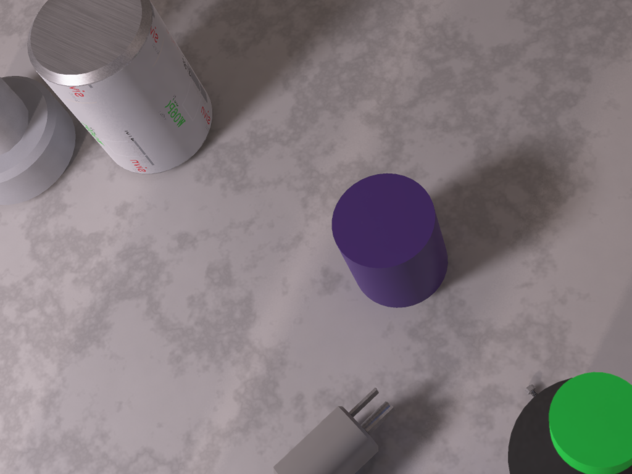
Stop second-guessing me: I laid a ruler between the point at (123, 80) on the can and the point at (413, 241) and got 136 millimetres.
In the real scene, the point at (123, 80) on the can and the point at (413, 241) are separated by 136 millimetres, point to point.
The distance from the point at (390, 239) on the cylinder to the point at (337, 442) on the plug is 79 millimetres.
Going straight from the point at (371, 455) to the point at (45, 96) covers 233 millimetres.
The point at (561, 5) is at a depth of 452 millimetres.
